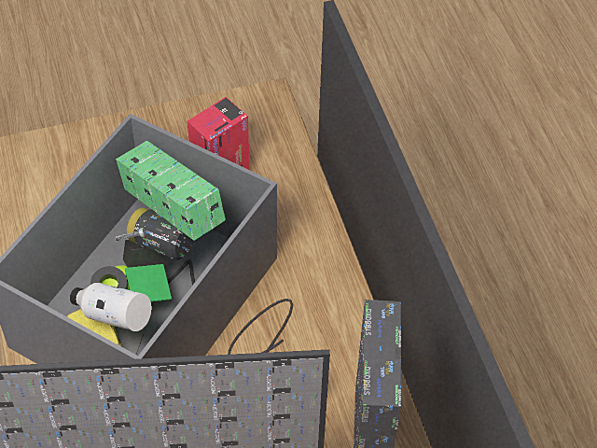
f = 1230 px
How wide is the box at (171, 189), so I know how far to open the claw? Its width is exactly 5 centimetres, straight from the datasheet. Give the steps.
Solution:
True size = 5.0 cm (given)
No estimate is needed, so the answer is 5.0 cm.
